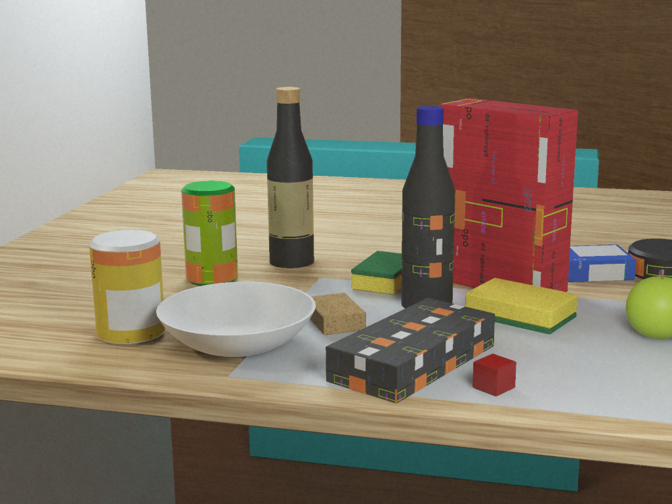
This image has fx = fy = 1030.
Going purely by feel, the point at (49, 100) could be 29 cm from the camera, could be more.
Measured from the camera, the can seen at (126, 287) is 108 cm away.
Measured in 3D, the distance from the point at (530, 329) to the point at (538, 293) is 5 cm.
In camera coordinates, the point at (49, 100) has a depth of 158 cm.
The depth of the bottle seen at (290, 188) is 133 cm.
